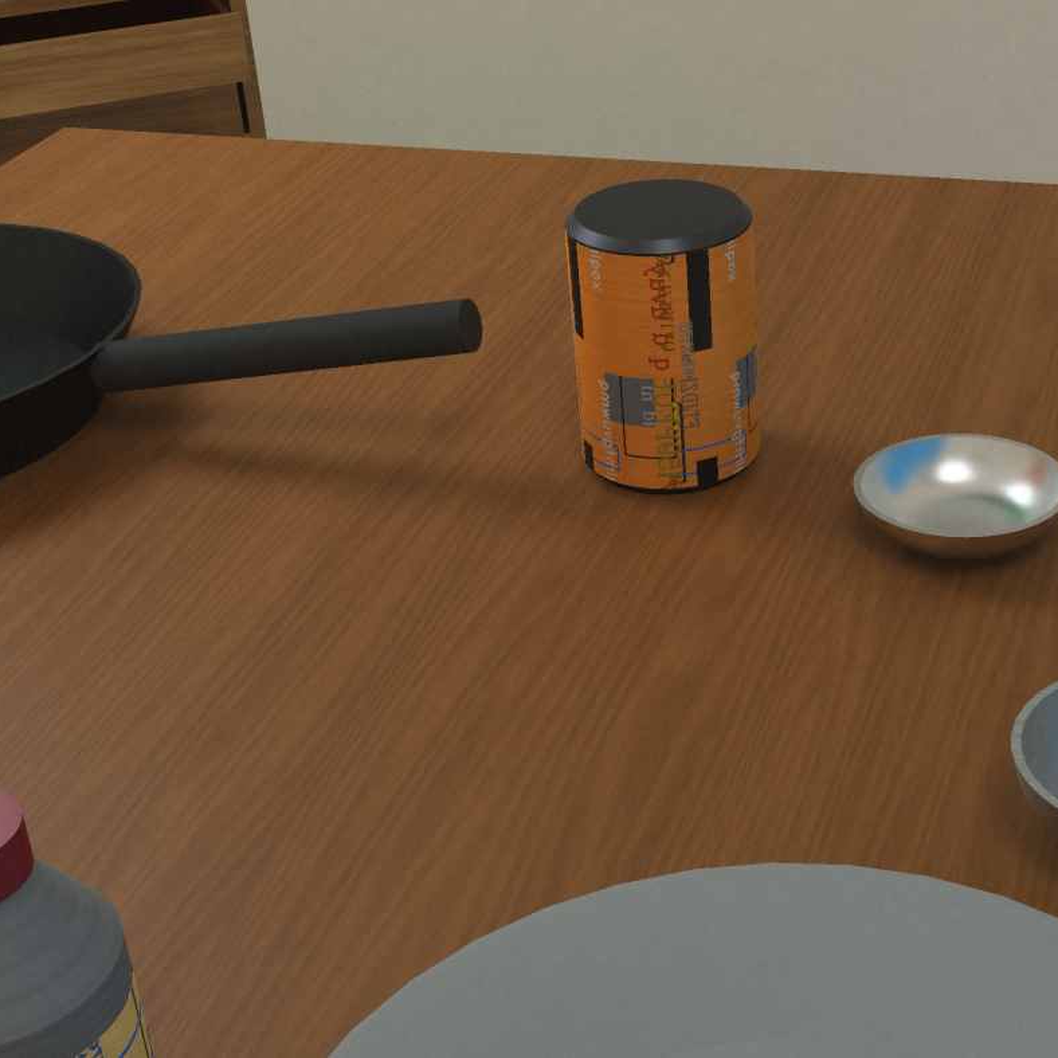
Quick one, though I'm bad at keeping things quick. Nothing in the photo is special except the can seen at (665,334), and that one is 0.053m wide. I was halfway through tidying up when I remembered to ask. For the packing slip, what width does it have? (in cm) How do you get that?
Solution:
True size = 5.3 cm (your figure)
Answer: 5.3 cm
